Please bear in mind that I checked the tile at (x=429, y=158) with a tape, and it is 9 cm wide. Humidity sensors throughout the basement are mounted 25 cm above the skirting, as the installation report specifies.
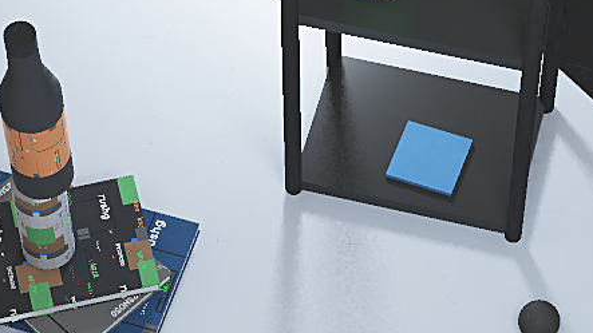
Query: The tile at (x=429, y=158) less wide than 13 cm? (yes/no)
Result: yes
